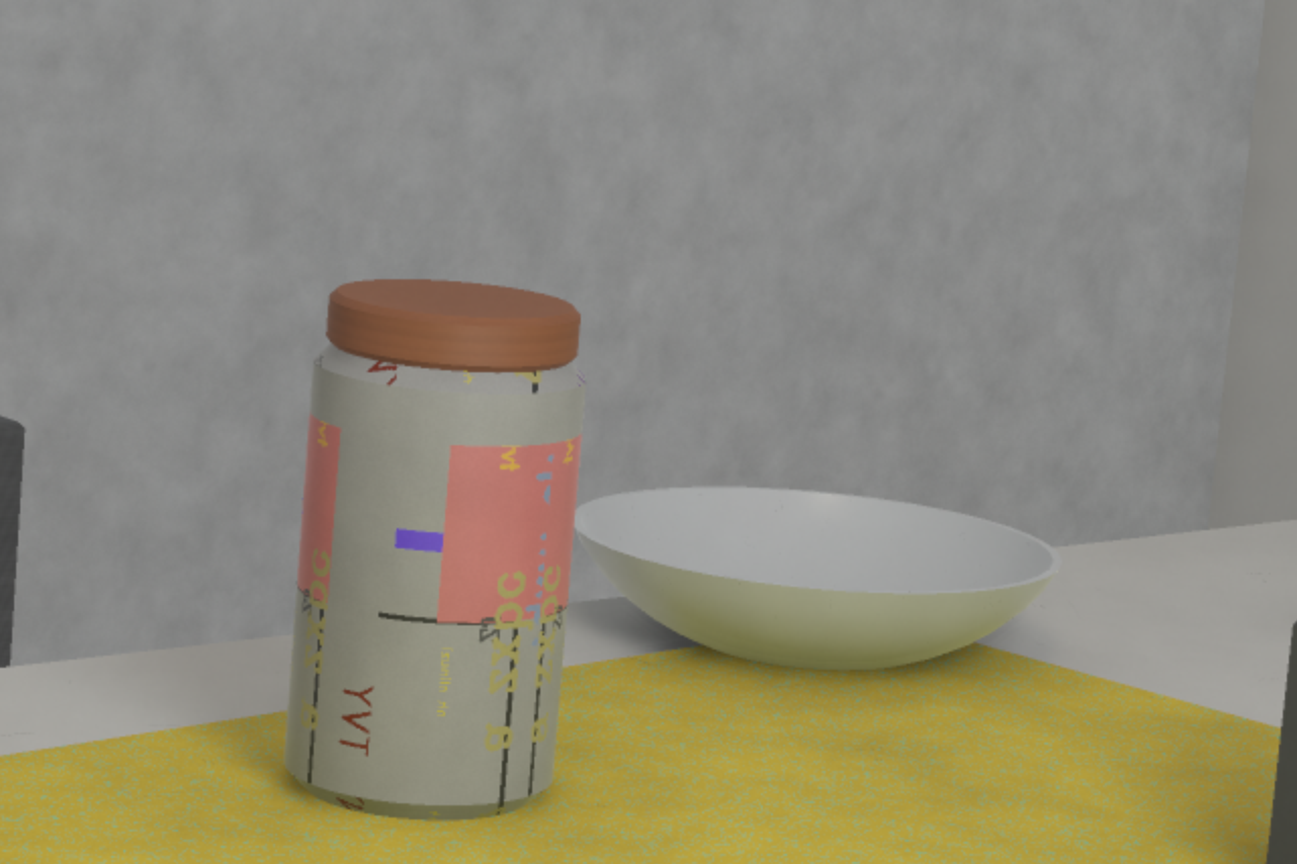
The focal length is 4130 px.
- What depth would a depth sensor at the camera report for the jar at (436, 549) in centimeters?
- 112.2 cm
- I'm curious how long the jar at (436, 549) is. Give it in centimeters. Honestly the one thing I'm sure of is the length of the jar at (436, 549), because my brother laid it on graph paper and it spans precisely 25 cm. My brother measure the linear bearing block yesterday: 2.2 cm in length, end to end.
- 25 cm
